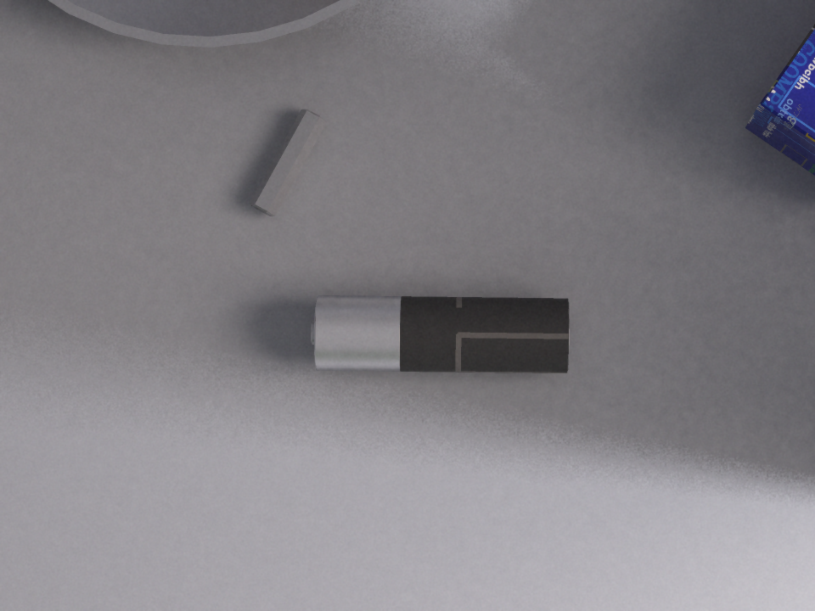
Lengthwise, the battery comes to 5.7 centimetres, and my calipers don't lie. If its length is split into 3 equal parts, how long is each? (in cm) 1.9 centimetres
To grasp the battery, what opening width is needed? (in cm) 1.7 centimetres
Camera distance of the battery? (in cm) 59.2 centimetres
